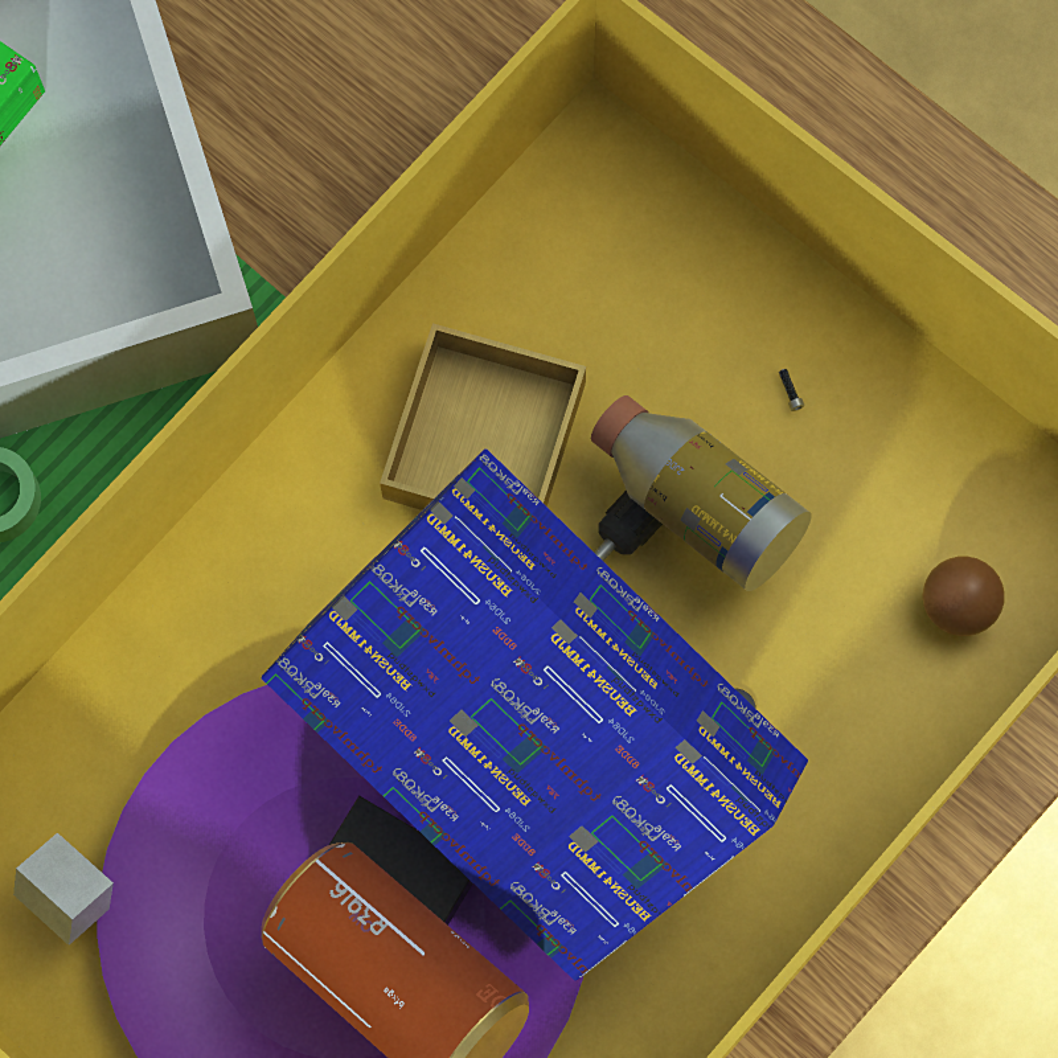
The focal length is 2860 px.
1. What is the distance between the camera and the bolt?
Roughly 1.5 m
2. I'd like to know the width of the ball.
Roughly 0.04 m
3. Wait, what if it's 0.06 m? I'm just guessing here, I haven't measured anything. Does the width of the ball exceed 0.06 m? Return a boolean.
False
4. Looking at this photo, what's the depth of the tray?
Roughly 1.51 m
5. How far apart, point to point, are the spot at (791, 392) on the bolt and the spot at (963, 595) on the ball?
Roughly 0.15 m
